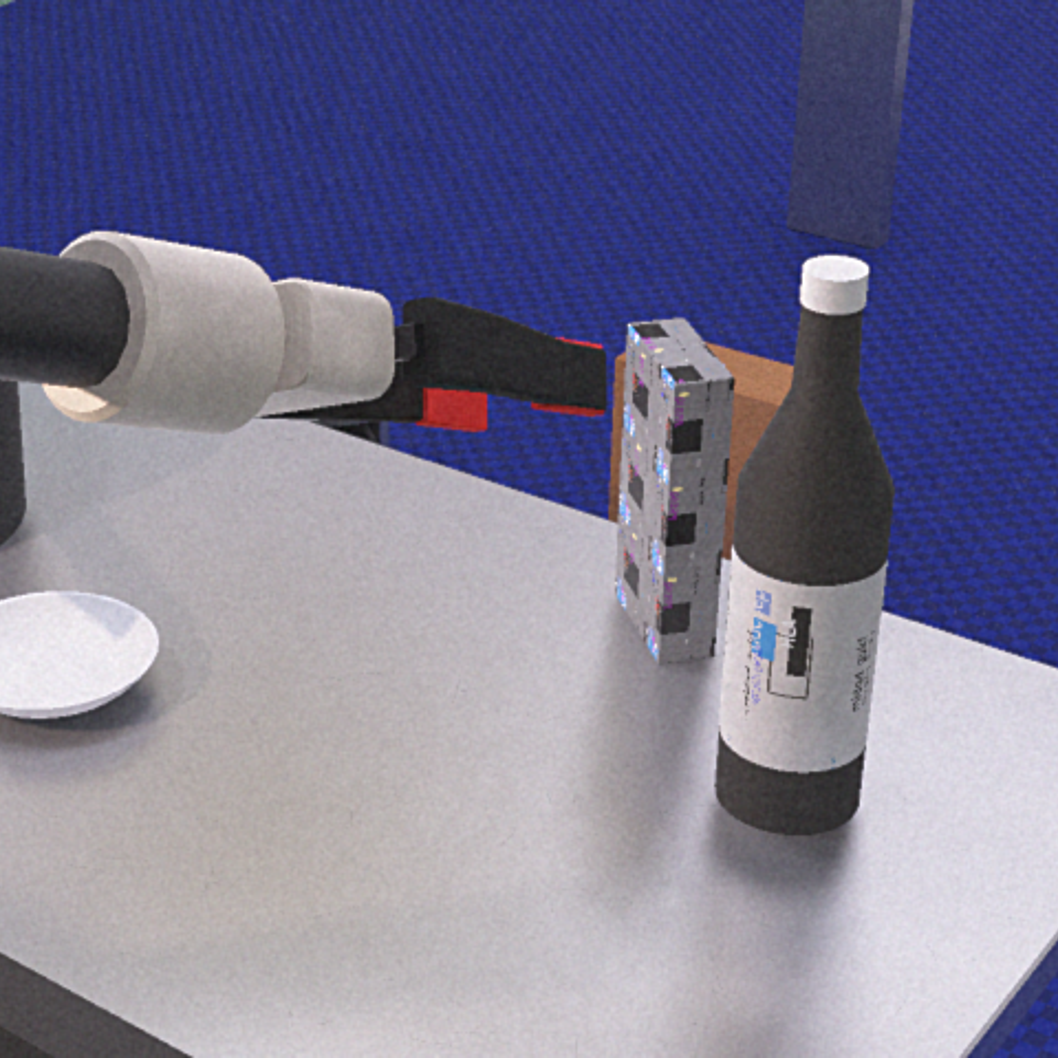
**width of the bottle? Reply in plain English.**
Around 73 mm, I'd say.

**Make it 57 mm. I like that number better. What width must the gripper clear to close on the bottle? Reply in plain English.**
Probably around 73 mm.

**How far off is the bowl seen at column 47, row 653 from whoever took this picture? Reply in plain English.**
1366 mm.

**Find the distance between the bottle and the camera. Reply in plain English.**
Maybe 1124 mm.

